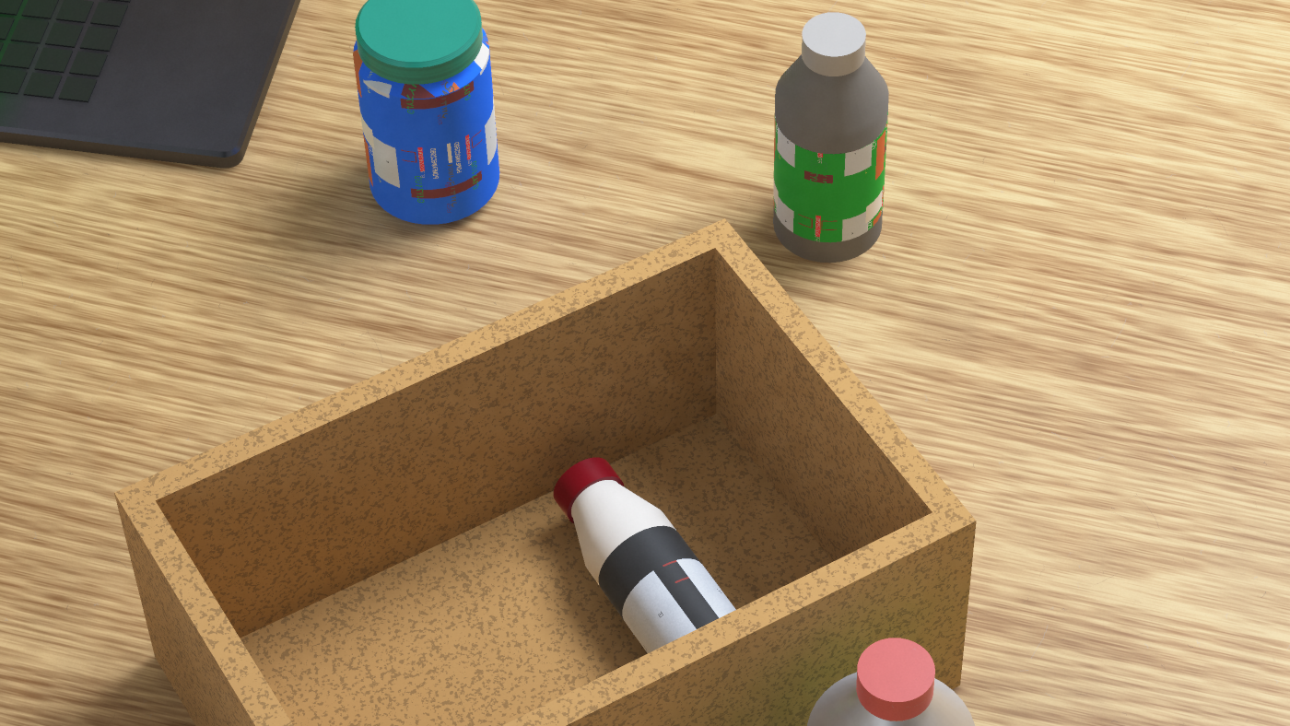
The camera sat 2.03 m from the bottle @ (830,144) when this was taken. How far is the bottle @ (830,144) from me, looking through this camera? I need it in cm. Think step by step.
Distance from the camera: about 203.0 cm (given)
Answer: 203.0 cm
